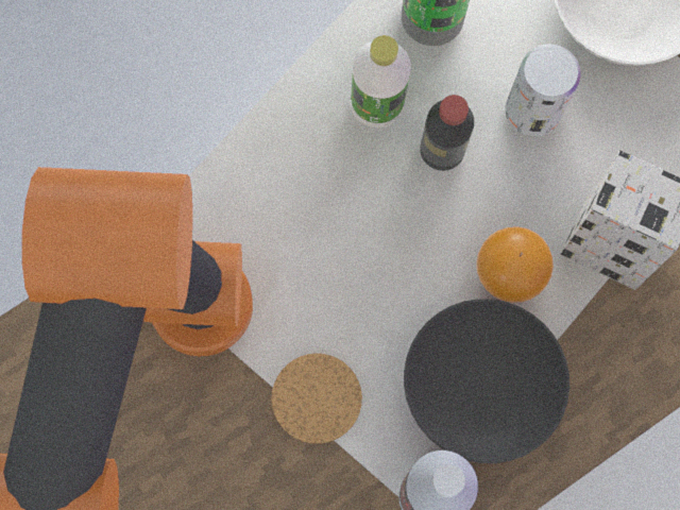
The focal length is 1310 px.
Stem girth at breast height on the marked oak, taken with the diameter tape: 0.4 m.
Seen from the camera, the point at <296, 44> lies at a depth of 2.6 m.
